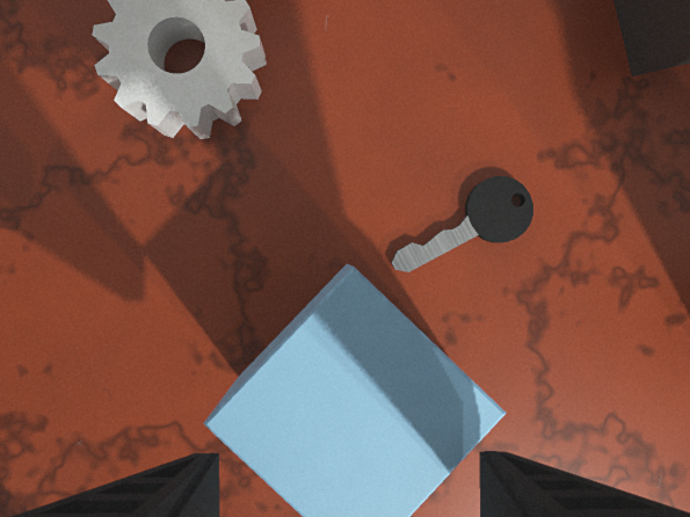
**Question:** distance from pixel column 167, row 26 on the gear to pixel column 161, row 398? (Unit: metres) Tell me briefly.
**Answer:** Approximately 0.101 m.

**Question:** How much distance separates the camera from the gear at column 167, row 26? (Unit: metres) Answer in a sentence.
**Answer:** The gear at column 167, row 26 sits about 0.145 m away.

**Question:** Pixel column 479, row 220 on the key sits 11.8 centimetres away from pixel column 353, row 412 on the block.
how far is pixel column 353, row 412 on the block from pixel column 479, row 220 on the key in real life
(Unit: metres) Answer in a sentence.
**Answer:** I get 0.118 m.

